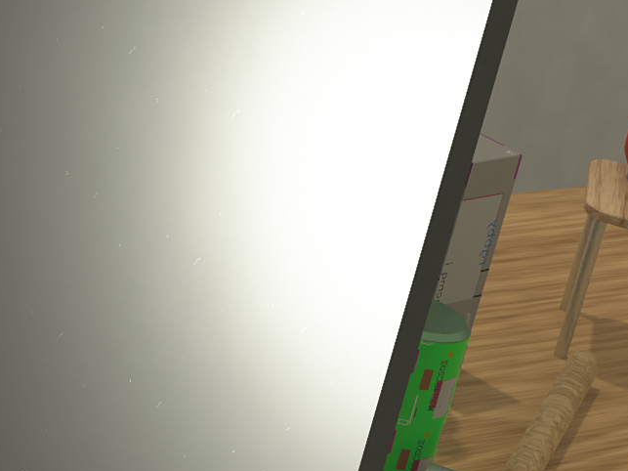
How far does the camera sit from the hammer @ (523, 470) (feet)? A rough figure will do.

roughly 9 ft

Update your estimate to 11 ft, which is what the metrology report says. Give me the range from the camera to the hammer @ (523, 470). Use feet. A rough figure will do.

11 ft

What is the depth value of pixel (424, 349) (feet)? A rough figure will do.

roughly 11 ft

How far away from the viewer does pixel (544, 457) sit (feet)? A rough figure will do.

roughly 11 ft

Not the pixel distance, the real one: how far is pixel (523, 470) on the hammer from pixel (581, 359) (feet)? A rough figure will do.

roughly 1 ft

